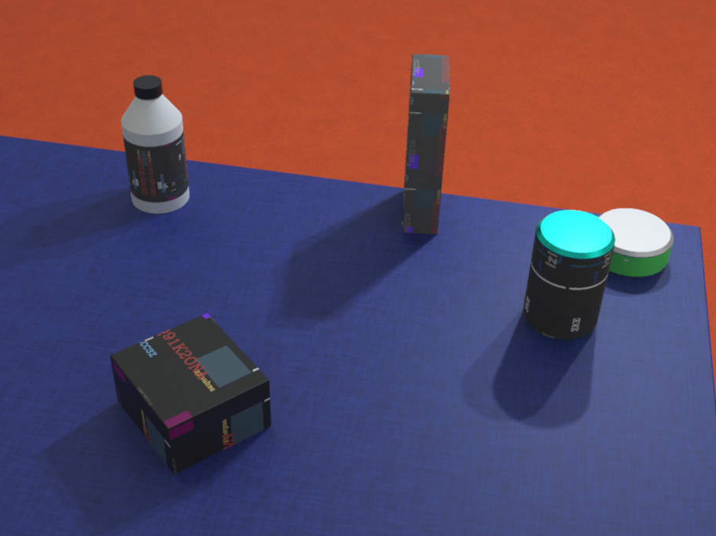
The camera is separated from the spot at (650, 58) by 316 cm.
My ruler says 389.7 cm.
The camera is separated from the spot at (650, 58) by 389.7 cm.
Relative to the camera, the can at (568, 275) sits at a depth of 121.1 cm.
